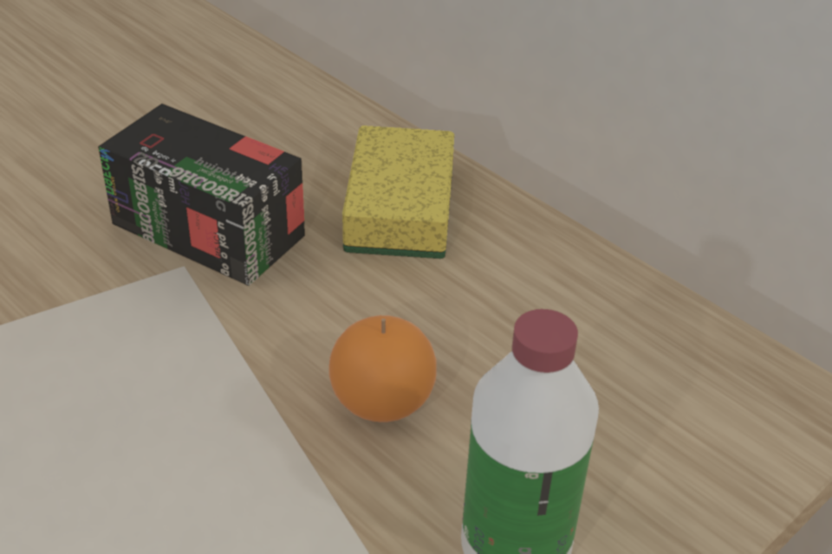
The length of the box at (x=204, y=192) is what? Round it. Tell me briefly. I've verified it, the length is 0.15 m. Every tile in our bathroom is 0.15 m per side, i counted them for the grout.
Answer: 0.15 m end to end.
